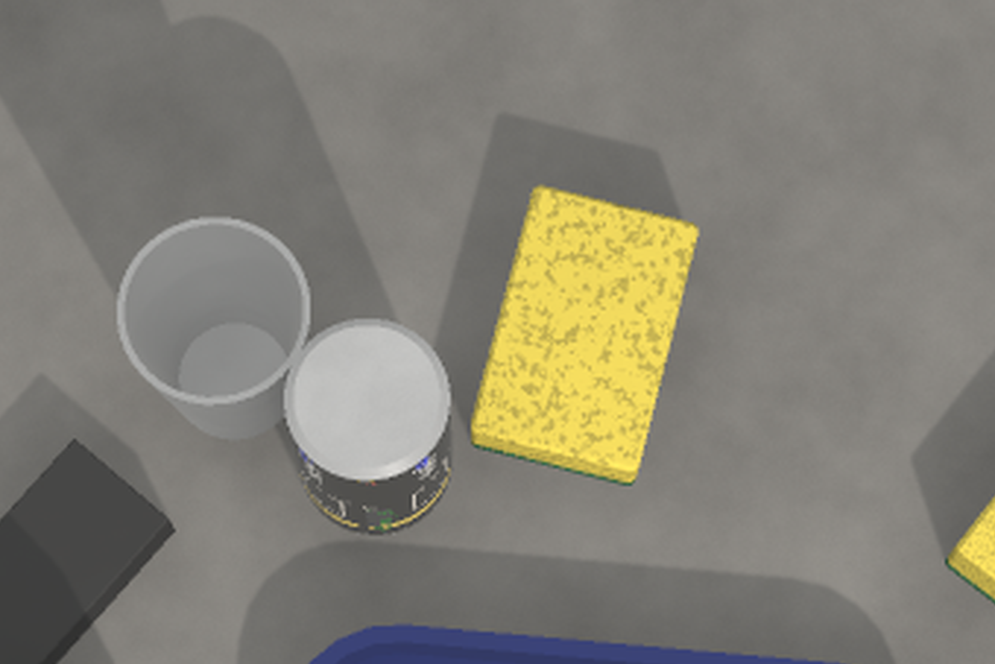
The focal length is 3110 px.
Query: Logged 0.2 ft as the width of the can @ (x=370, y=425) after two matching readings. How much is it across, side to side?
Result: 0.2 ft.
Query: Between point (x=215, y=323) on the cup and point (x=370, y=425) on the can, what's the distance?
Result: 0.5 ft.
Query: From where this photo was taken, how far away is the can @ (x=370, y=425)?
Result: 3.9 ft.
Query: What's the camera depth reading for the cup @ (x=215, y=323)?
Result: 4.3 ft.
